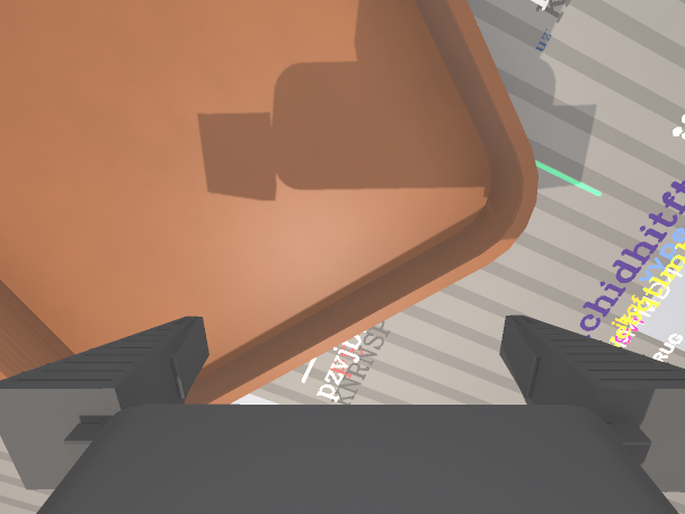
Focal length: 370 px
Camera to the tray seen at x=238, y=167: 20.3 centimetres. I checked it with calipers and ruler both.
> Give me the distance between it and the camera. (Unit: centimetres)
20.3
